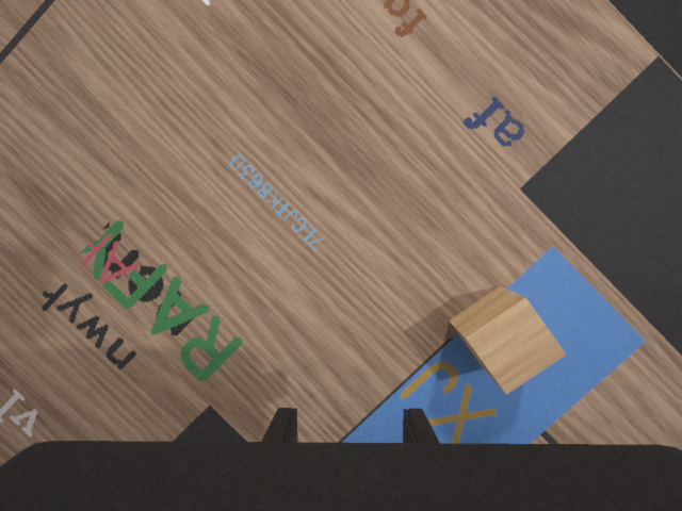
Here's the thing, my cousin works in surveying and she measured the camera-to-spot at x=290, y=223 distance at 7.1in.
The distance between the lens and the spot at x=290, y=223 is 7.1in.
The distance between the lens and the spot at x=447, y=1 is 6.7in.
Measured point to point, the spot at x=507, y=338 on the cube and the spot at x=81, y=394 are 7.8in apart.
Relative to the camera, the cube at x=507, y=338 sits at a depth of 6in.
